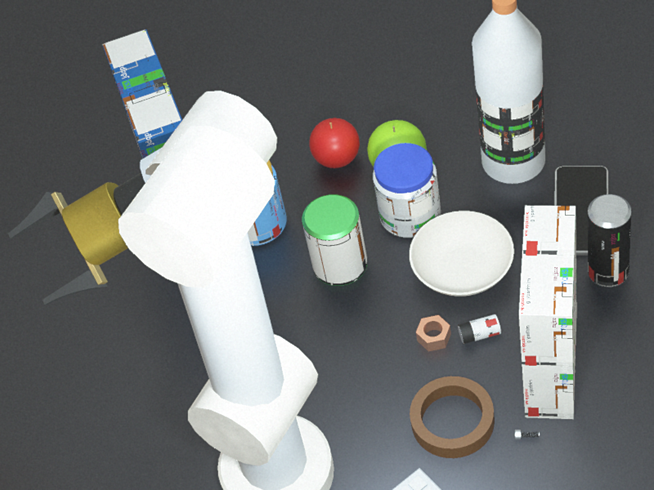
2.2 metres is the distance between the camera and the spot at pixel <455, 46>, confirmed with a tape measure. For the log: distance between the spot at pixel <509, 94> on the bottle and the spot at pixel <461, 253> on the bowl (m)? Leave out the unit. 0.21
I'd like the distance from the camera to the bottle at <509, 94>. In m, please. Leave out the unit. 1.9
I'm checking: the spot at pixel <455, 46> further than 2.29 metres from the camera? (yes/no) No.
